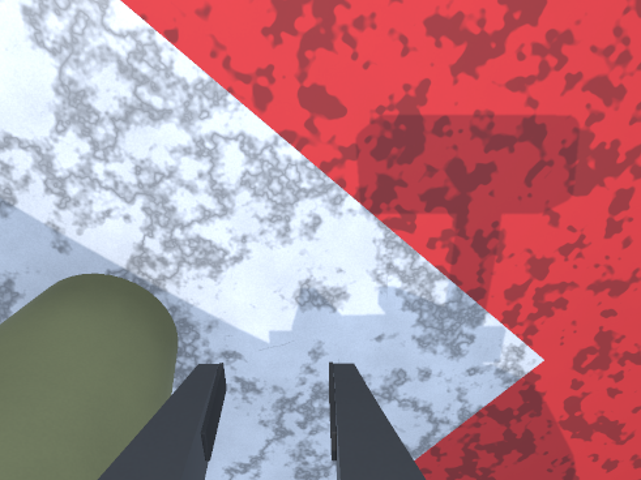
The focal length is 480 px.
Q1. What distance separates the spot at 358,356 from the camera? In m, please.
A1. 0.224

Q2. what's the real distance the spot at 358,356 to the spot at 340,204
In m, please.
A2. 0.076

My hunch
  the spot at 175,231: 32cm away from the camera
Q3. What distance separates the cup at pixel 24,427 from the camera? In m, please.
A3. 0.112

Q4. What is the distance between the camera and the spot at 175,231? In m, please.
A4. 0.194

